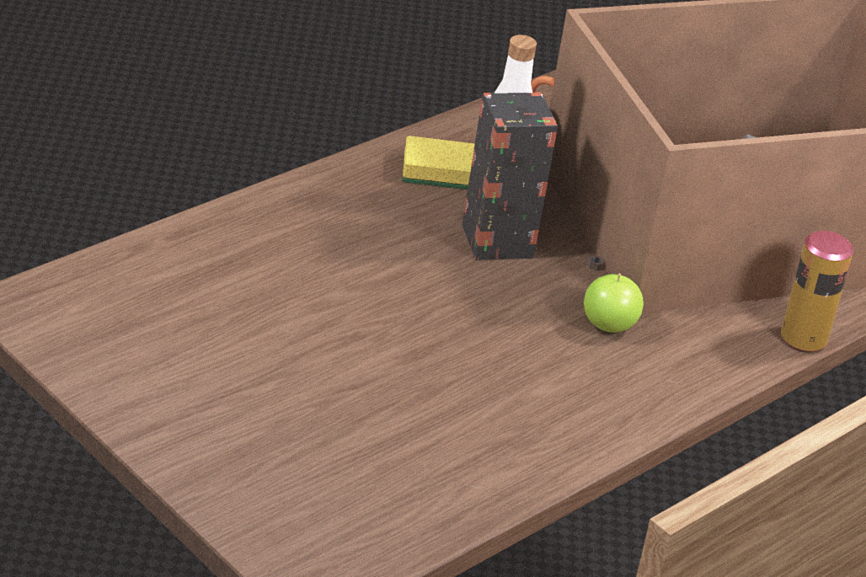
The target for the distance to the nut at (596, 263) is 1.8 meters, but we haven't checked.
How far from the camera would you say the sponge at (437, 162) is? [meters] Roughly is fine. 2.6
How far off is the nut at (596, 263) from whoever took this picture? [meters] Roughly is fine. 2.5
